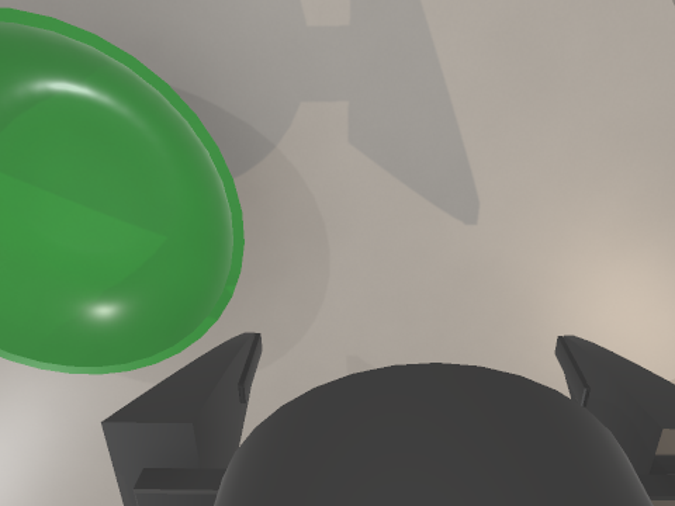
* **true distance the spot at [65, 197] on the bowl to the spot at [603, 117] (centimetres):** 16.3
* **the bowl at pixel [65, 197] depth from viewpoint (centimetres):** 17.2
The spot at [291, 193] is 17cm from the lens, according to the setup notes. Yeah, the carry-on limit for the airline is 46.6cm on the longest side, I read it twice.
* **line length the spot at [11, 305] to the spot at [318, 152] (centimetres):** 10.7
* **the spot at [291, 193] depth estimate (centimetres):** 17
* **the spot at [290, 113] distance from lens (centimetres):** 15.8
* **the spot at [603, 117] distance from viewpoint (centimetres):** 15.5
